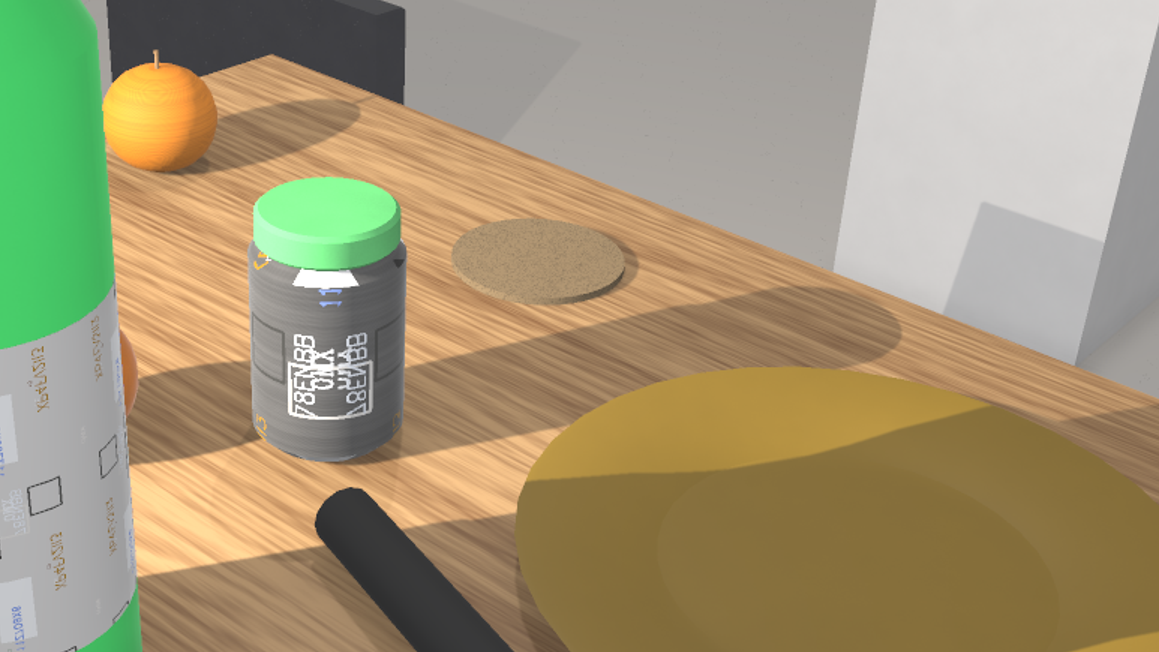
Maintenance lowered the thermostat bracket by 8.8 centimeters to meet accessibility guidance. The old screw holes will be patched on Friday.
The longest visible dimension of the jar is 11.6 centimeters.
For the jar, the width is 6.2 centimeters.
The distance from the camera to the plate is 63.3 centimeters.
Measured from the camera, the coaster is 85.2 centimeters away.
